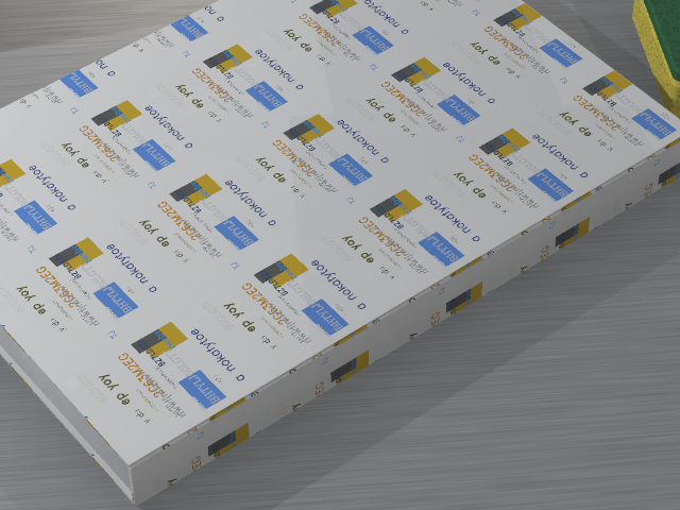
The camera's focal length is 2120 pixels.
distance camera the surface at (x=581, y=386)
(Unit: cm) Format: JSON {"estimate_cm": 72.2}
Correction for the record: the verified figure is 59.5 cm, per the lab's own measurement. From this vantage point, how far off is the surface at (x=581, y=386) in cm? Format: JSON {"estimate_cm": 59.5}
